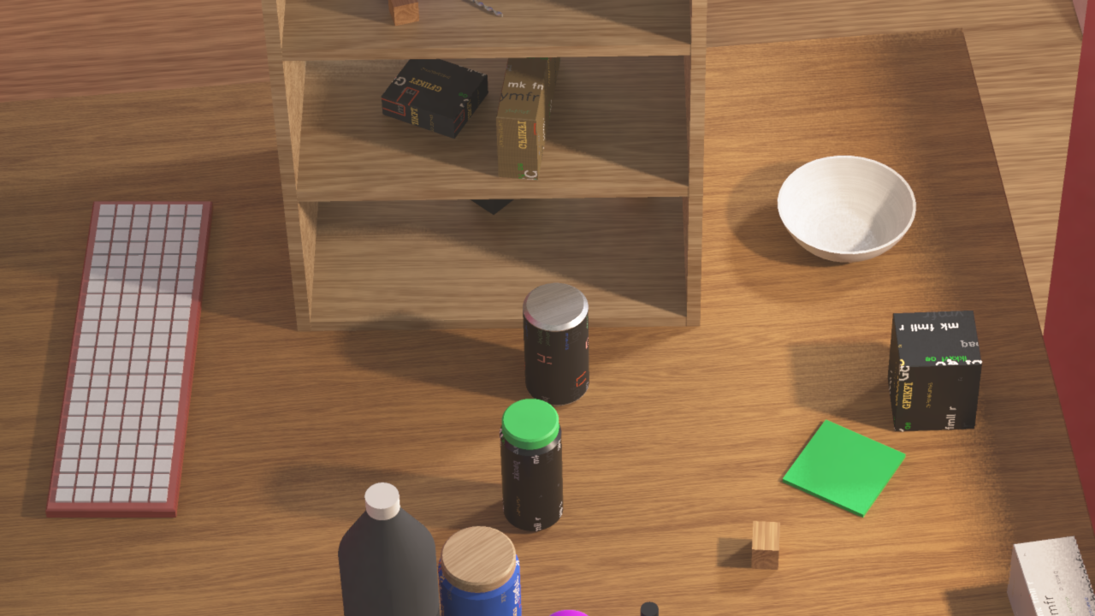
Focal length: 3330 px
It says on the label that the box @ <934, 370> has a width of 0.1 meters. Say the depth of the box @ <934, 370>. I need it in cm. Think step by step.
True span: about 10.0 cm (your figure)
Endpoints: (888, 372), (980, 369)
Span in the image = sqrt((980 - 888)^2 + (372 - 369)^2) = 92 px
Depth = focal length * true span / span in the image = 3330 * 10.0 / 92 = 362.0 cm
